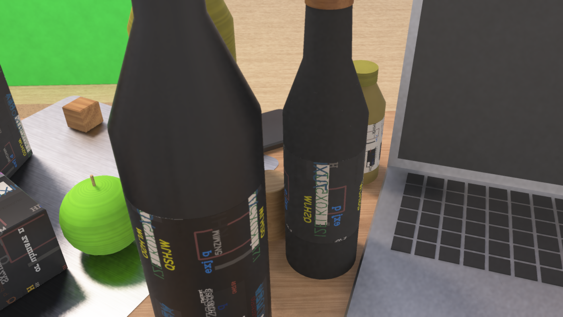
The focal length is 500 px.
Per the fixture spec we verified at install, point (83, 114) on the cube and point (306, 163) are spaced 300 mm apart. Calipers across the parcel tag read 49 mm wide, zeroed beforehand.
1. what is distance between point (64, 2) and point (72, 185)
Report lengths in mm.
1836
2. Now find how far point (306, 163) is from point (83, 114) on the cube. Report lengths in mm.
300
